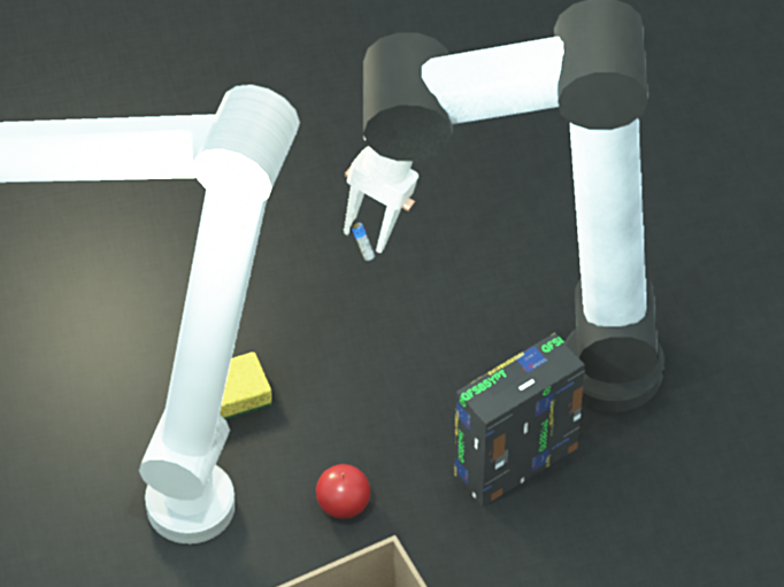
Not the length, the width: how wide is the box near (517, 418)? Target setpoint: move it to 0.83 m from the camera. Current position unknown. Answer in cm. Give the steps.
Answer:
Distance ≈ 381.3 cm
Opposite edges: (454, 458), (583, 379)
Size in the image = √((583 − 454)² + (458 − 379)²) = 151 px
Focal length ≈ 2880 px
Real size = distance × size in the image / focal length = 381.3 × 151 / 2880 = 20.0 cm
